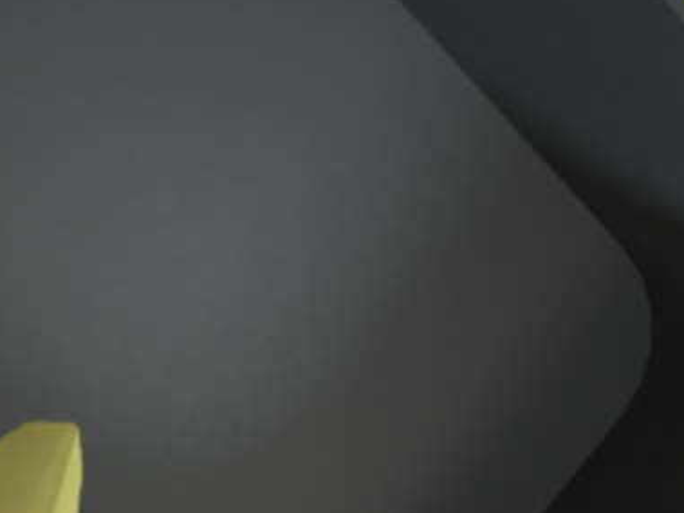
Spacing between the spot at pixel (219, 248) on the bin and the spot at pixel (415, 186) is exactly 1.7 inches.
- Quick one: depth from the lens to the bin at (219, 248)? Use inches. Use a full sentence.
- In camera coordinates, the bin at (219, 248) has a depth of 7 inches.
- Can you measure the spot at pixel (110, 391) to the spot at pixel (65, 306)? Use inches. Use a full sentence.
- From the spot at pixel (110, 391) to the spot at pixel (65, 306) it is 0.7 inches.
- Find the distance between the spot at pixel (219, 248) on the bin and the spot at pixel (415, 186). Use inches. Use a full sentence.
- The distance from the spot at pixel (219, 248) on the bin to the spot at pixel (415, 186) is 1.7 inches.
